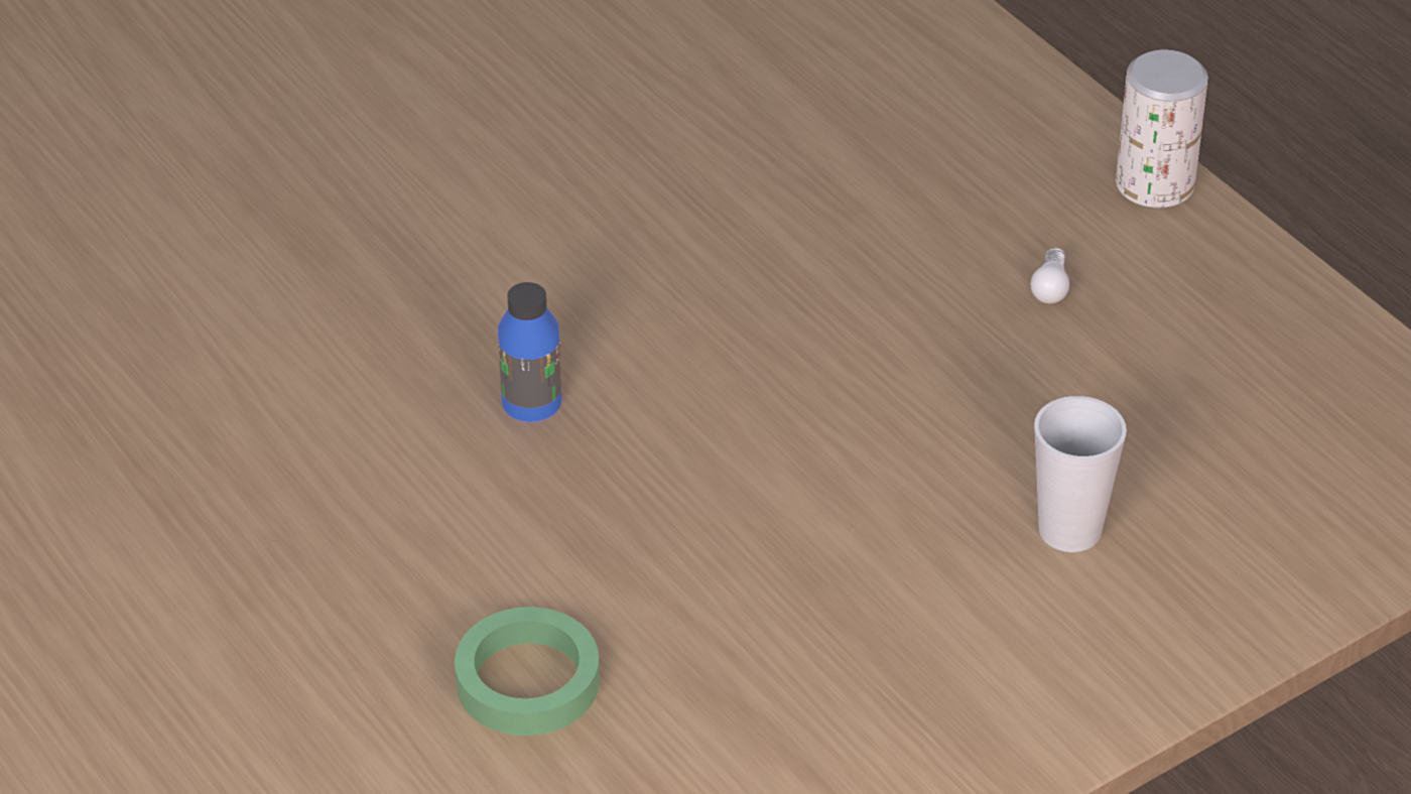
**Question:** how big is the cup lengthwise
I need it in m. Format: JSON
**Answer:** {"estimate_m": 0.12}

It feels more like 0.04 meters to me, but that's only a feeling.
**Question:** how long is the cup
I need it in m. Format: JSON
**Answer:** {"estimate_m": 0.12}

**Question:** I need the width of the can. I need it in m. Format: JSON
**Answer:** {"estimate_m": 0.06}

